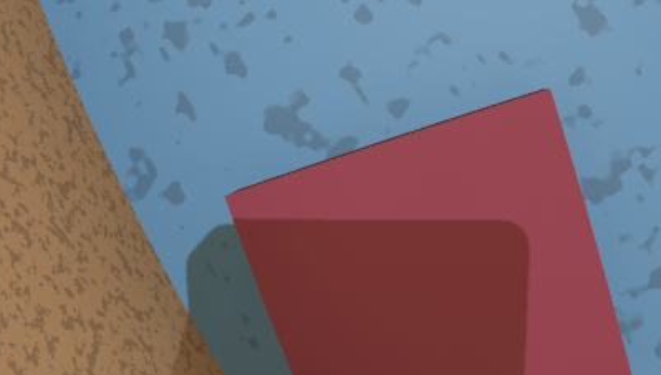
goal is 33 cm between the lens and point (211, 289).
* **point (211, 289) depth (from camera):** 14.3 cm
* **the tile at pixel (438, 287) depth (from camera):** 12.6 cm
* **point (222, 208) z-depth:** 14.1 cm
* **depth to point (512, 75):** 12.8 cm
